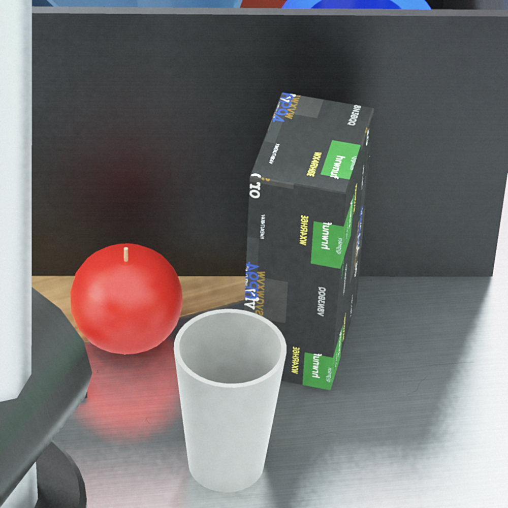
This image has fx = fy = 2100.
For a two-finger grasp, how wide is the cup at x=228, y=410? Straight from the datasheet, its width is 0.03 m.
The stated value is 0.03 m.
